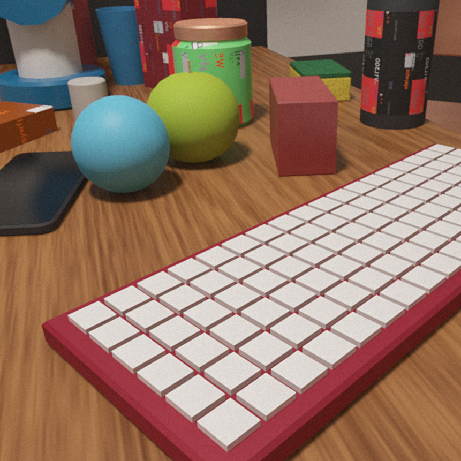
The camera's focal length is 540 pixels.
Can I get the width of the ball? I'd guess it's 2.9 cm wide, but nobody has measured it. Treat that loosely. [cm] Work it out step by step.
Distance from the camera ~ 39.9 cm
Endpoints: (85, 109), (155, 179)
Apparent size = sqrt((155 - 85)**2 + (179 - 109)**2) = 99 px
Real size = distance from the camera * apparent size / focal length = 39.9 * 99 / 540 = 7.3 cm
